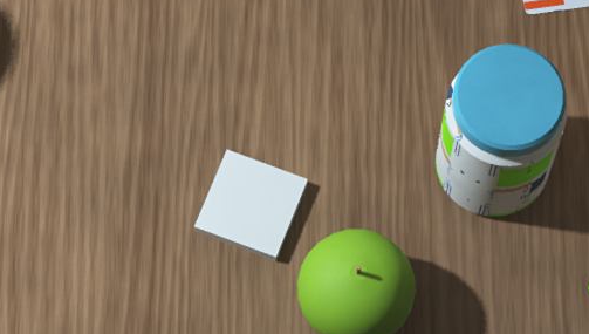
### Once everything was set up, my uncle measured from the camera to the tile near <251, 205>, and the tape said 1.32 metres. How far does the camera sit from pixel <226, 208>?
1.32 metres

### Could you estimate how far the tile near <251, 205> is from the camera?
1.32 metres

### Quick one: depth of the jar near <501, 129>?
1.23 metres

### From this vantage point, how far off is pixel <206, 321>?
1.31 metres

